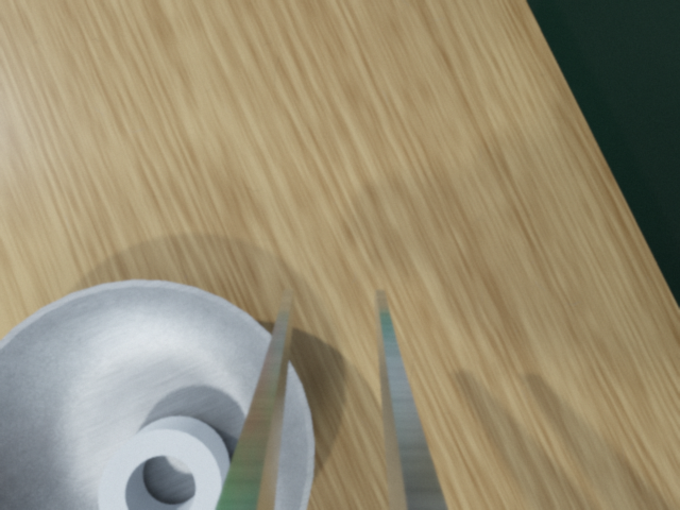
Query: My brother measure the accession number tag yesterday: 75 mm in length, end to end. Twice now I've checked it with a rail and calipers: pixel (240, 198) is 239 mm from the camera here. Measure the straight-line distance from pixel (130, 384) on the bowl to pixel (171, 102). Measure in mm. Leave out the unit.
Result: 176
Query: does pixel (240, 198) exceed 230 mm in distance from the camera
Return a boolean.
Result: True
